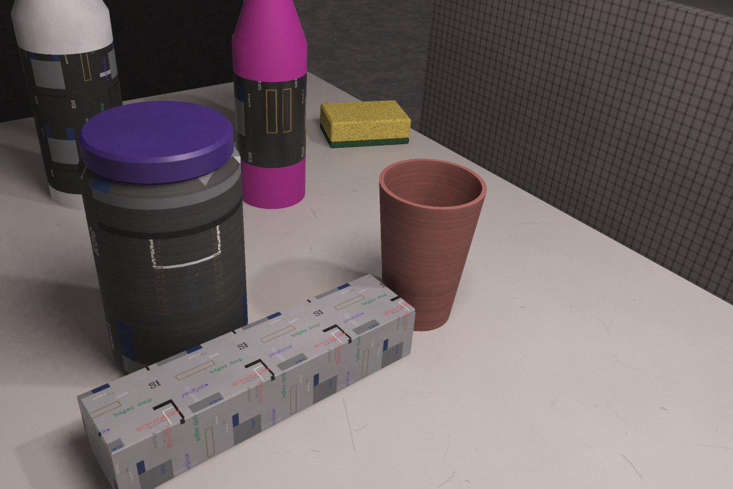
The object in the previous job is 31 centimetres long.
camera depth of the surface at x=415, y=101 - 291 centimetres.
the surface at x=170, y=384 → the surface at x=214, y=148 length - 13 centimetres.
